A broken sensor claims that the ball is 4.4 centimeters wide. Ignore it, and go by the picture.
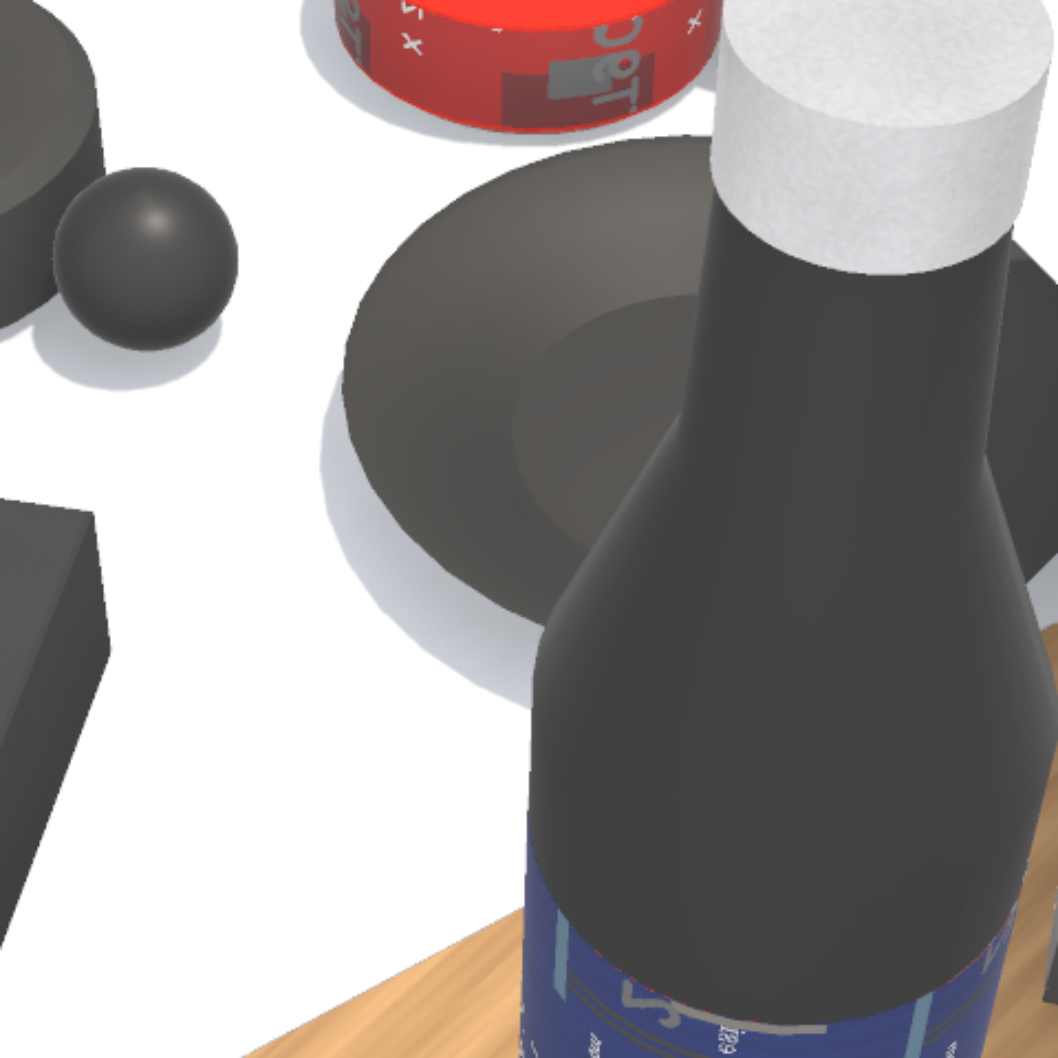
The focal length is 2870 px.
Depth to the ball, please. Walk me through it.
True size ≈ 3.4 cm
Edges: (54, 258), (236, 258)
Size in pixels = 236 − 54 = 182 px
Distance = focal length × true size ÷ size in pixels = 2870 × 3.4 ÷ 182 = 53.6 cm
